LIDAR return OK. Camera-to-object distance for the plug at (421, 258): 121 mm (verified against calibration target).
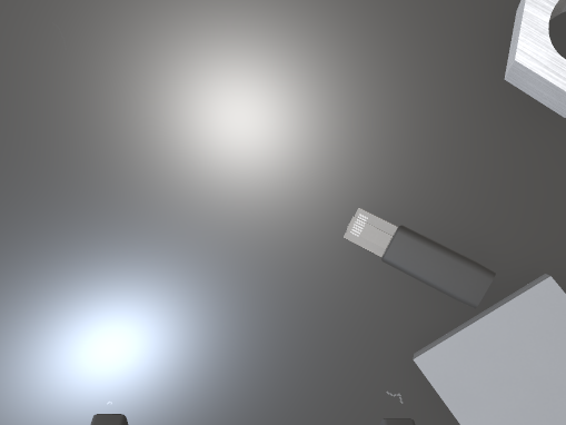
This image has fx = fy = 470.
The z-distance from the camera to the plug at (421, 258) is 121 mm.
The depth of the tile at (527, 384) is 117 mm.
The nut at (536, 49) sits 108 mm from the camera.
